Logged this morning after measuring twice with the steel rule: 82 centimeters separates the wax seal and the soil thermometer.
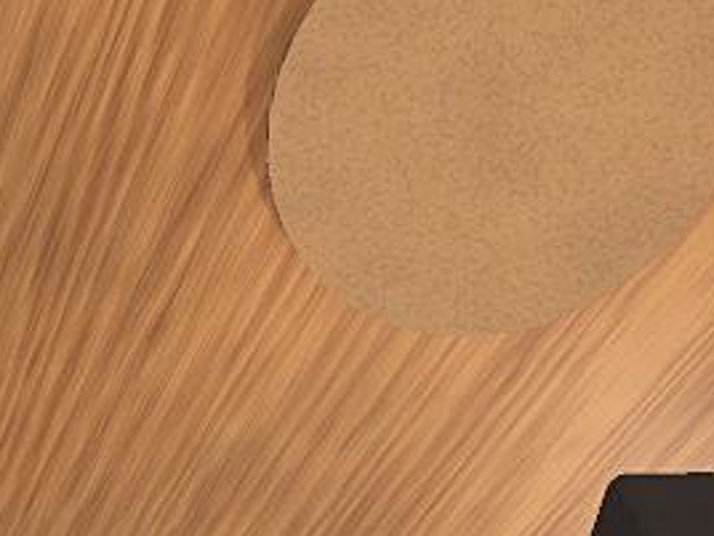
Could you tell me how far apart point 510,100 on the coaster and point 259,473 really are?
~11.5 centimeters

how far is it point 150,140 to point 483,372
~10.3 centimeters

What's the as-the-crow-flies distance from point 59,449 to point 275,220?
~8.6 centimeters

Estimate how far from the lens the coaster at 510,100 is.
~20.4 centimeters

